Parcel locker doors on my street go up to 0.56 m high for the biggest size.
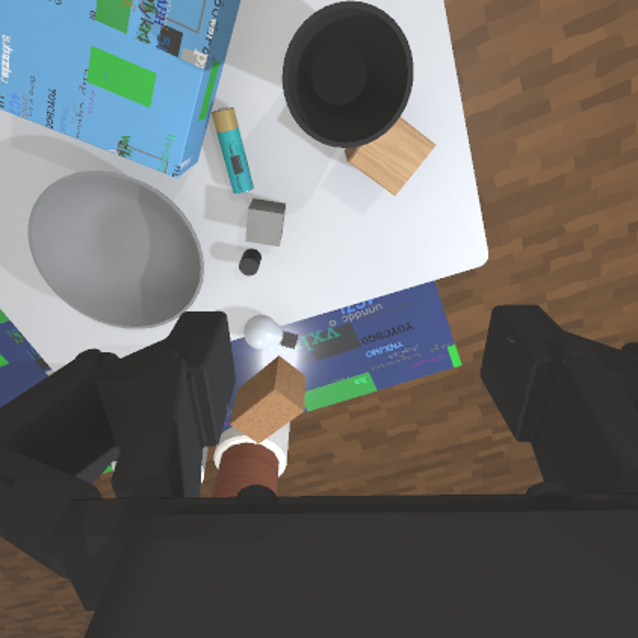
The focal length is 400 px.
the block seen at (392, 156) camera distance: 0.288 m
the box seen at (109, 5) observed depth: 0.226 m
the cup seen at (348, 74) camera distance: 0.294 m
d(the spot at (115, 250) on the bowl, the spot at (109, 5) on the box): 0.204 m
